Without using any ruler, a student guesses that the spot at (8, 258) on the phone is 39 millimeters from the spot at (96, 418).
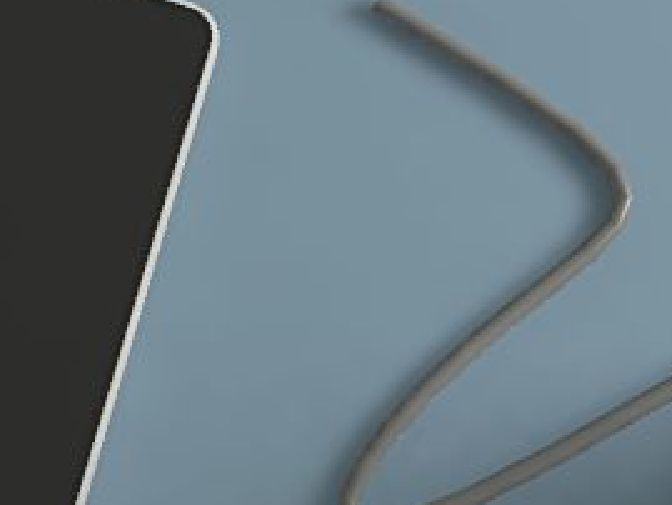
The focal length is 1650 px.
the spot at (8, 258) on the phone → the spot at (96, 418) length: 49 millimeters
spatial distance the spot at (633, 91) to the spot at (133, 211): 148 millimeters
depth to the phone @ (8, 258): 438 millimeters
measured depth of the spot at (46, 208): 442 millimeters
